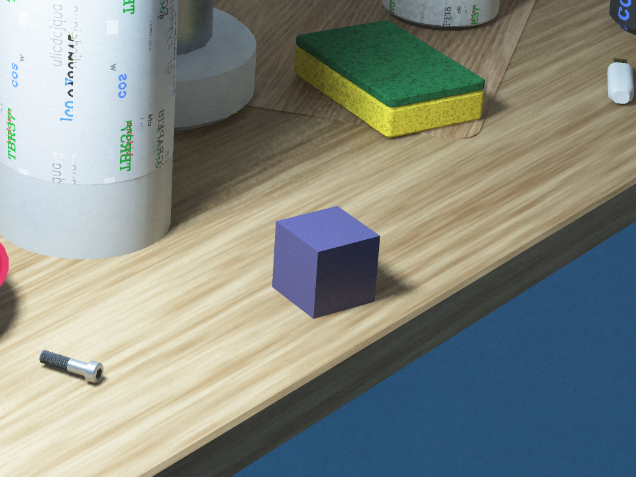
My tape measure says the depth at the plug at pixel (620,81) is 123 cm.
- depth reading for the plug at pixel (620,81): 123 cm
